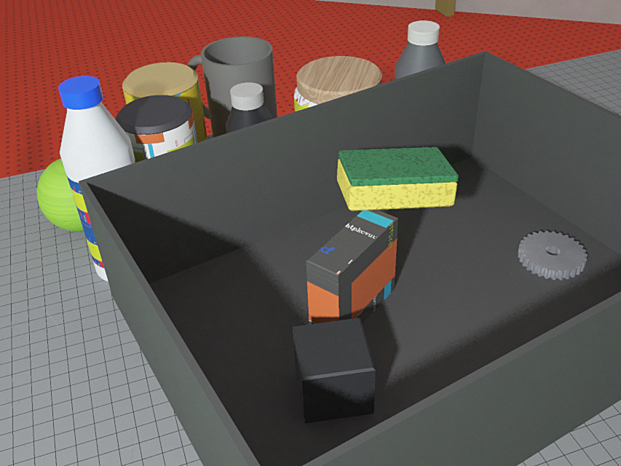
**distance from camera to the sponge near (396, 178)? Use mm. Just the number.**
519

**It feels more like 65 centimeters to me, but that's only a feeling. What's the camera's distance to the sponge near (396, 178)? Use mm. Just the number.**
519

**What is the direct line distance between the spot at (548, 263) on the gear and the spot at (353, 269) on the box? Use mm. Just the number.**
190

